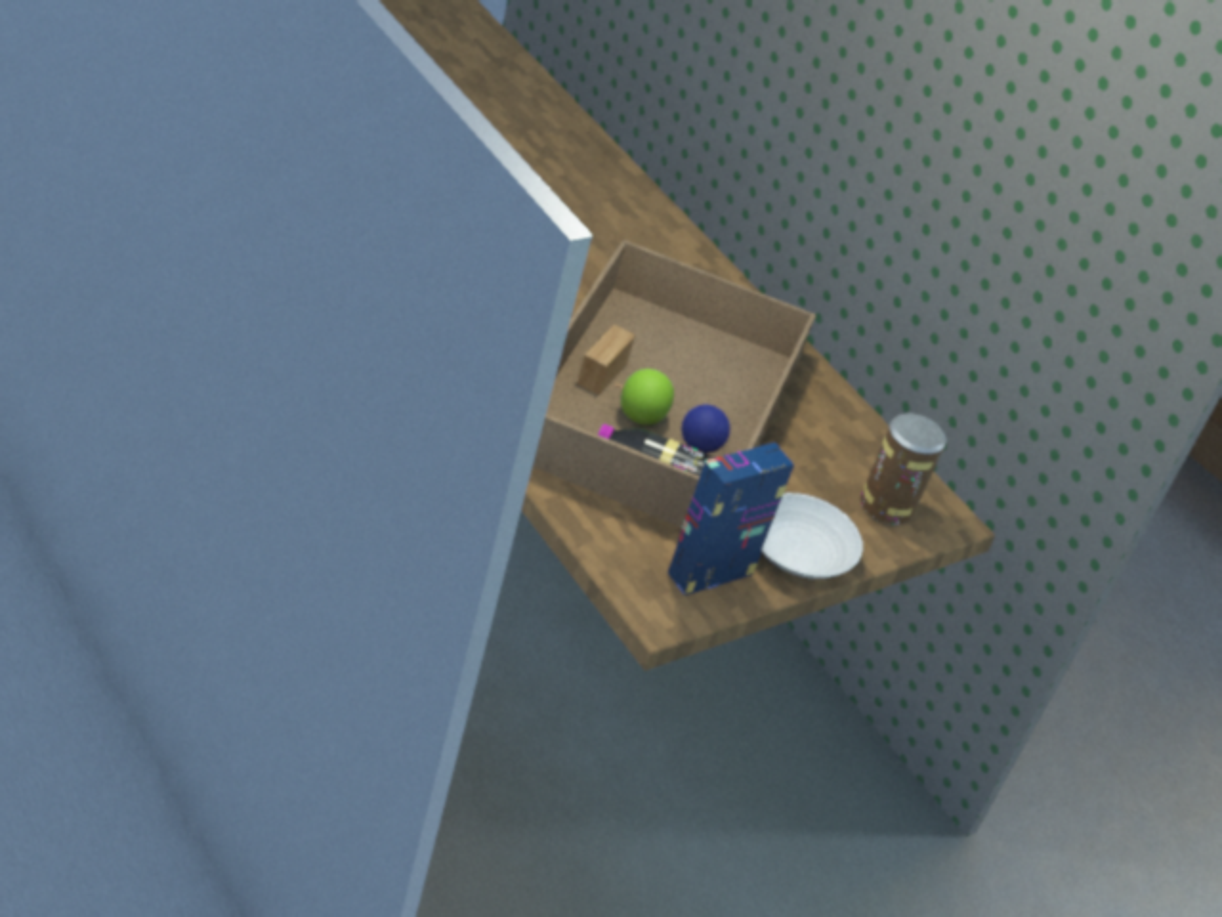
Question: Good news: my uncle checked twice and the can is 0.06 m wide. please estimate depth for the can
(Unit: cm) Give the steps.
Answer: Physical size = 6.0 cm (from the question)
Edge pixels: (877, 459), (928, 480)
Apparent size = sqrt((928 - 877)^2 + (480 - 459)^2) = 55 px
Focal length: about 1910 px
Depth = focal length * physical size / apparent size = 1910 * 6.0 / 55 = 208.4 cm
